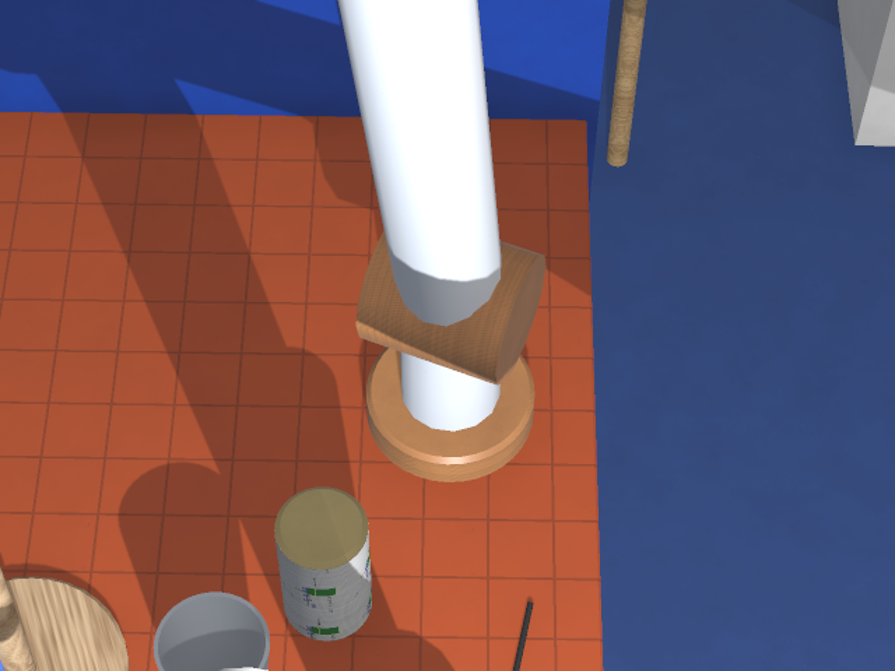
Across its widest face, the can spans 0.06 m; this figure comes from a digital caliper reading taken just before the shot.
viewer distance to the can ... 1.4 m
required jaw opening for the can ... 0.06 m
